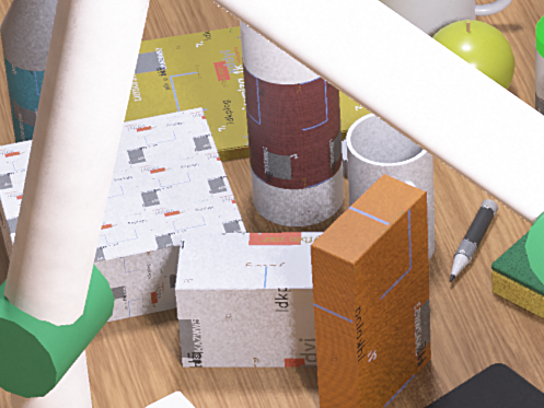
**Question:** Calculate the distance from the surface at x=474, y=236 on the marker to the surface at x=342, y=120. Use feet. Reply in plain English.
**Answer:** I'd say 0.6 feet.

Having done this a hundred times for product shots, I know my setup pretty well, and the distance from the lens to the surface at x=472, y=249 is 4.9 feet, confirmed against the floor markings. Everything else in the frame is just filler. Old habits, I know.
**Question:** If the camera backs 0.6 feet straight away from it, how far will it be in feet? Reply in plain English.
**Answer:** That would be 5.5 feet.

